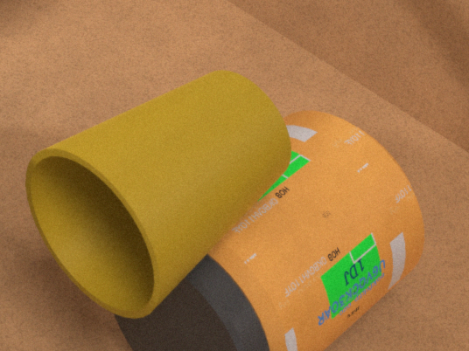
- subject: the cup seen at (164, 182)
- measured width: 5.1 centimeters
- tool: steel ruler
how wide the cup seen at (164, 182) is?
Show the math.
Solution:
Physical span ≈ 5.1 cm (given)
There's nothing to calculate: the width is 5.1 cm.
